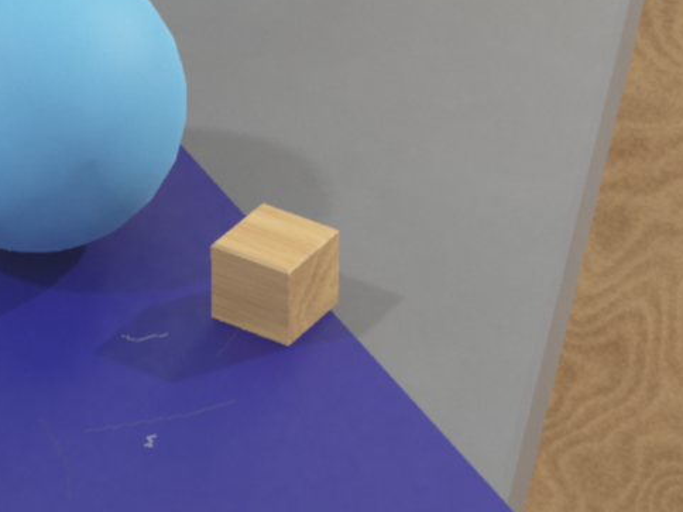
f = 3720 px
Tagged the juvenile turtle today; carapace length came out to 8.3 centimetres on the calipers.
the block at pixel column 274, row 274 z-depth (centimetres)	78.9
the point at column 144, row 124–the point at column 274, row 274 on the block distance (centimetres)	4.3
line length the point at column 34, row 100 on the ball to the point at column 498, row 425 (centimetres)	11.9
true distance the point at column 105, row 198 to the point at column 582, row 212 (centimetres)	12.3
